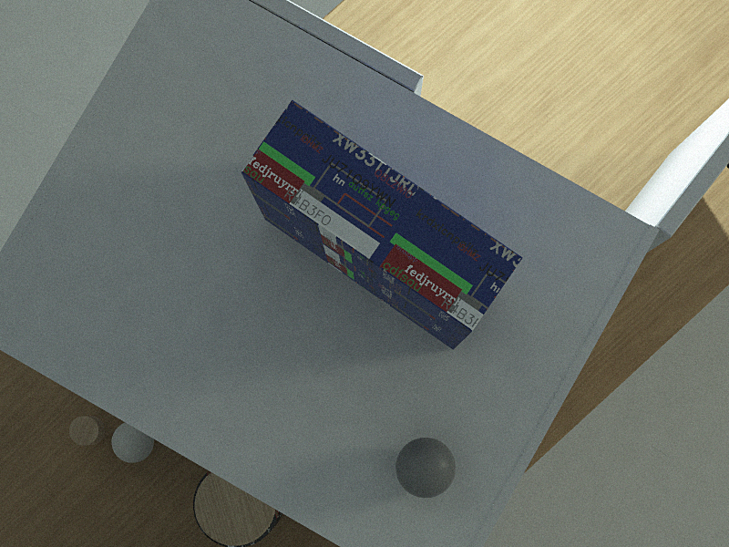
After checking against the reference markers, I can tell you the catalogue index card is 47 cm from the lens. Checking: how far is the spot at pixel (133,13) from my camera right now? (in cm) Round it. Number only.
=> 274
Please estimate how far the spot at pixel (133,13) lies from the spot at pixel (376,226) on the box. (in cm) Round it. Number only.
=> 188
